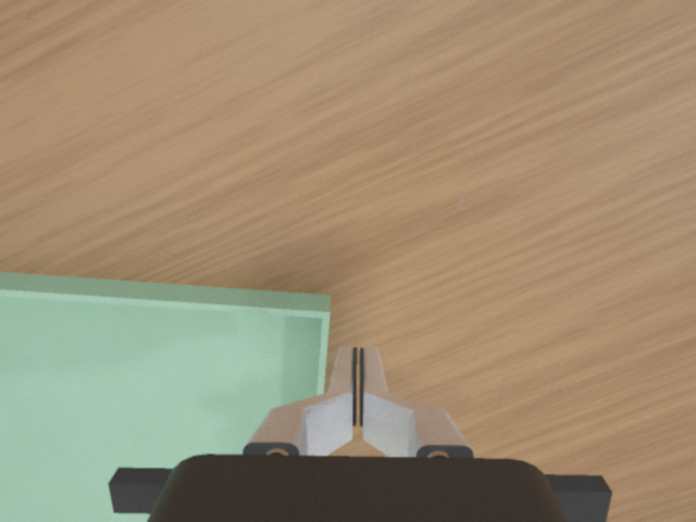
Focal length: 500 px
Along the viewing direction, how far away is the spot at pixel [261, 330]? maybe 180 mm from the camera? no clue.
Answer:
Roughly 210 mm
